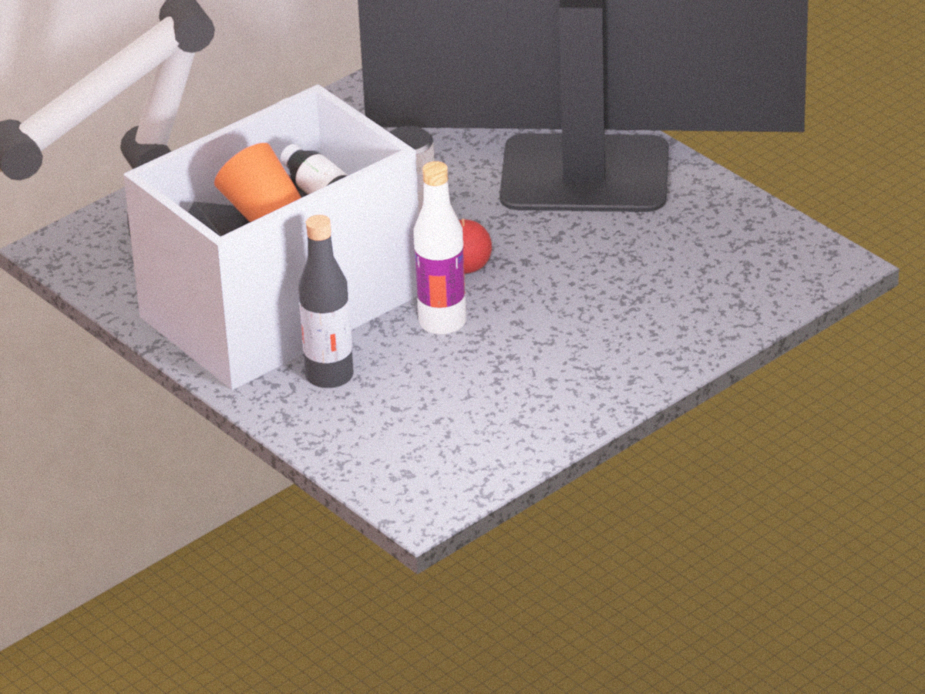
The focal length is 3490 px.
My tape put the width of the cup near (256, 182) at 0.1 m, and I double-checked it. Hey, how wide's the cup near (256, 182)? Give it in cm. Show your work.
Actual span ≈ 10.0 cm (your figure)
There's nothing to calculate: the width is 10.0 cm.
